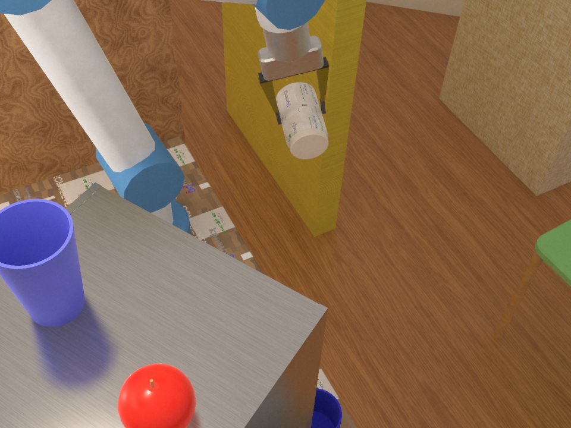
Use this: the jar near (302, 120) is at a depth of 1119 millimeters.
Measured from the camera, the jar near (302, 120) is 1119 millimeters away.
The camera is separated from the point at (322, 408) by 944 millimeters.
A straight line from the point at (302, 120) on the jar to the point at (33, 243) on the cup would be 630 millimeters long.
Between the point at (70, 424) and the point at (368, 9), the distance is 2750 millimeters.
